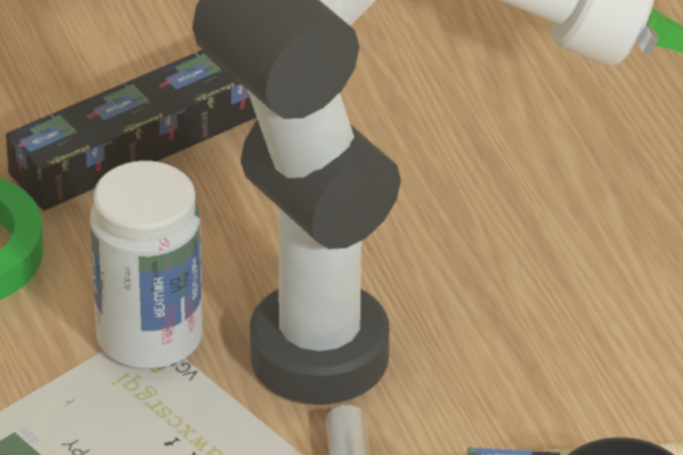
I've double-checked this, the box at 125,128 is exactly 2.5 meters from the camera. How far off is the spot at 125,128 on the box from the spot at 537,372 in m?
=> 0.33 meters
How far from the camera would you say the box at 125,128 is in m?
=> 2.5 meters
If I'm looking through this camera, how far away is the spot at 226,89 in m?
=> 2.53 meters
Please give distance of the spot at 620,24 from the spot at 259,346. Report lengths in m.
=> 0.31 meters
